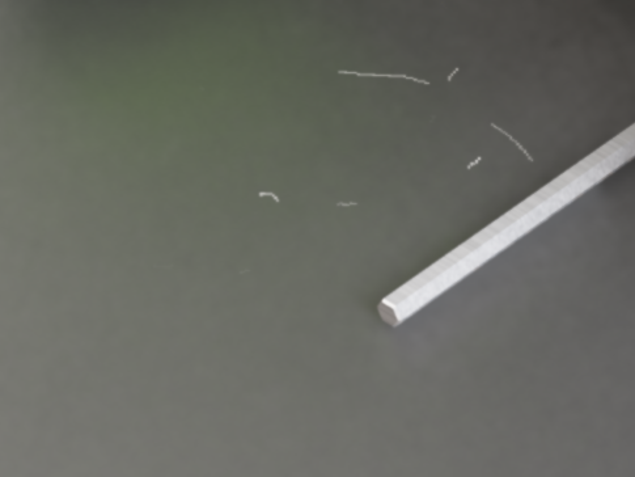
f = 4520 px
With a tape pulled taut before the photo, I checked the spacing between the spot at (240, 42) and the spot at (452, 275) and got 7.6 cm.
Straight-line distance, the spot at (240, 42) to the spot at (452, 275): 7.6 cm.
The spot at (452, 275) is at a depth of 73.5 cm.
